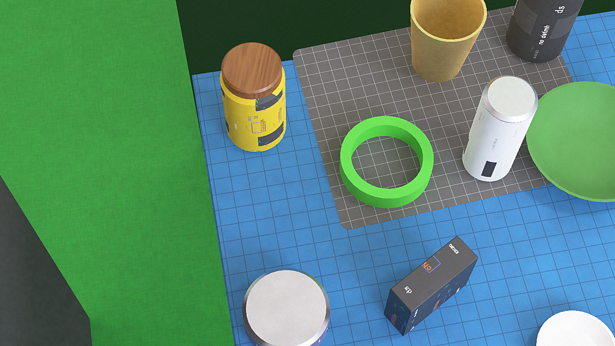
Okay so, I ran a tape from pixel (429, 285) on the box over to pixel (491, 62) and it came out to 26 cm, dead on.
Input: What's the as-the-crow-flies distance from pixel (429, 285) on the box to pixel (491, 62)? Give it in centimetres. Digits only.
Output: 26
